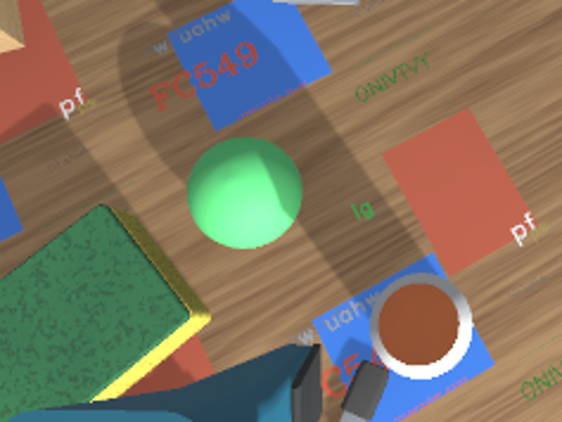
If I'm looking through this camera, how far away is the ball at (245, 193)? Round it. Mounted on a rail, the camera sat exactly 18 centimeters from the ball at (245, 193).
Relative to the camera, the ball at (245, 193) sits at a depth of 18 centimeters.
